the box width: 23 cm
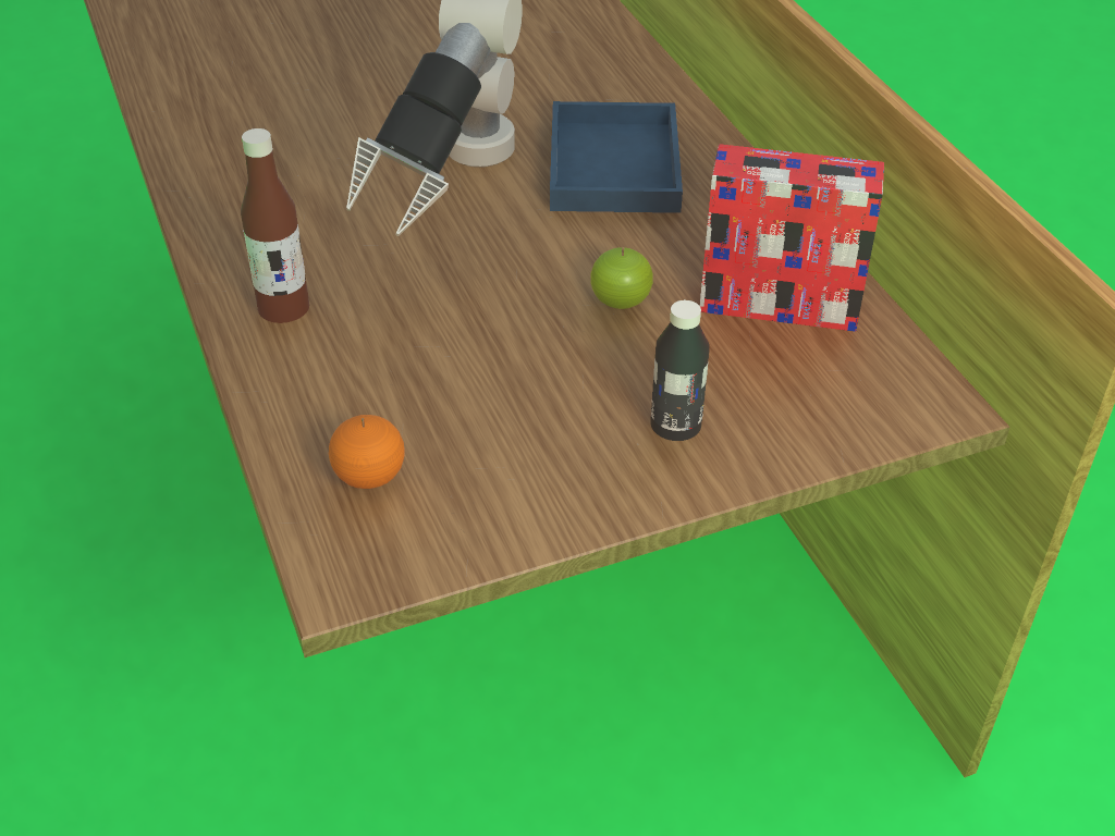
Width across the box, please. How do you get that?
Physical size = 23.0 cm (your figure)
Answer: 23.0 cm
